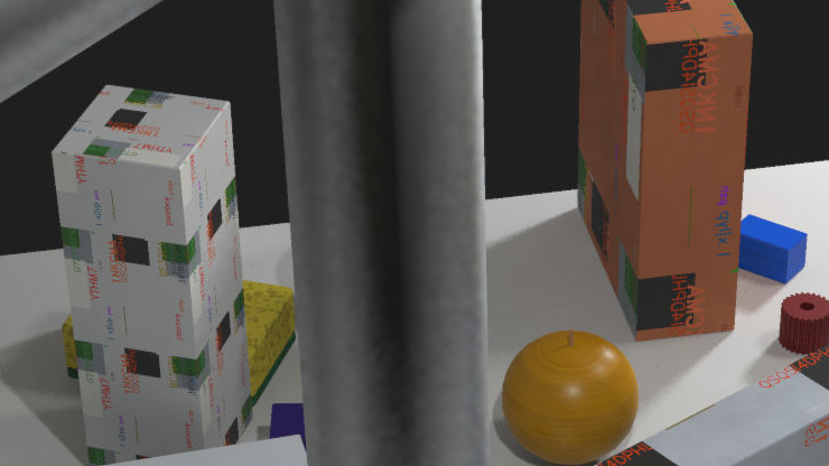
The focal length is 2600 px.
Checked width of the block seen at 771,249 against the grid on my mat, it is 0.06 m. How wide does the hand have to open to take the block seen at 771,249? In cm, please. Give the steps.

Actual span = 6.0 cm, as given
No estimate is needed, so the answer is 6.0 cm.
